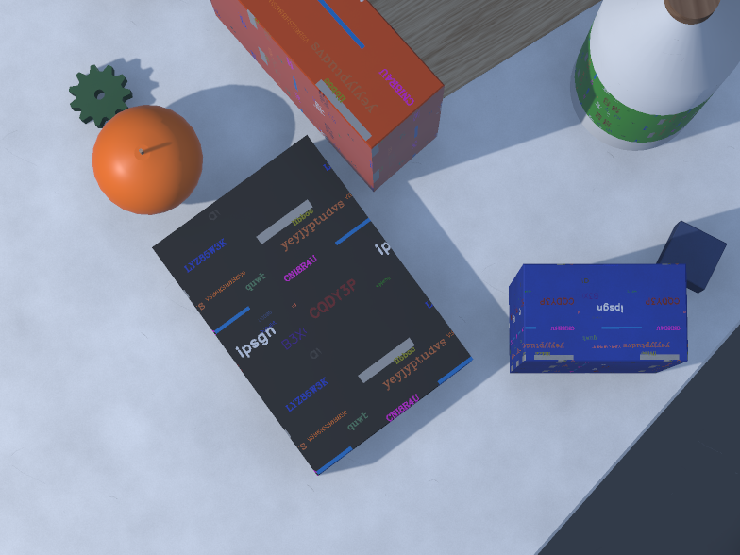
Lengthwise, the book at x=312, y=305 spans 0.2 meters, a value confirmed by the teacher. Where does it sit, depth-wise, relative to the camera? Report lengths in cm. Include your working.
Real size ≈ 20.0 cm (your figure)
Opposite edges: (228, 191), (395, 418)
Apparent size = √((395 − 228)² + (418 − 191)²) = 282 px
Focal length ≈ 2270 px
Distance = focal length × real size ÷ apparent size = 2270 × 20.0 ÷ 282 = 161.0 cm
